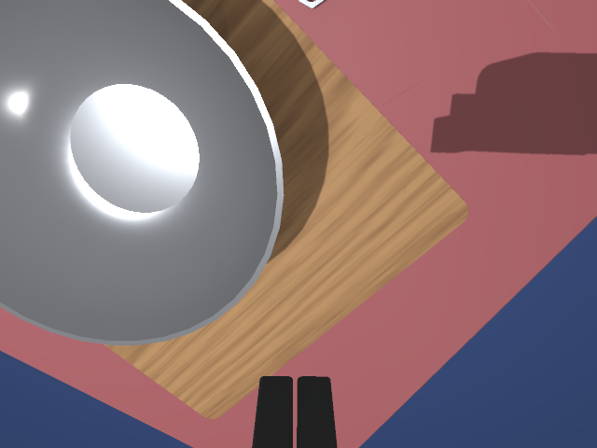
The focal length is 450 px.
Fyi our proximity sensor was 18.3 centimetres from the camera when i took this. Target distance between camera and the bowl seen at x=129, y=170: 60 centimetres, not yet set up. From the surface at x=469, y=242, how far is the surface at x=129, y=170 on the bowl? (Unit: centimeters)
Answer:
About 21.5 centimetres
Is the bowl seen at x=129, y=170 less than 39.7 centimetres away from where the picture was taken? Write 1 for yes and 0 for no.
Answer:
1
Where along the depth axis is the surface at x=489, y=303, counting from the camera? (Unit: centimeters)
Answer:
About 29.7 centimetres
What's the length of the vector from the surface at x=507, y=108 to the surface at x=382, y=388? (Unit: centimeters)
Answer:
About 21 centimetres
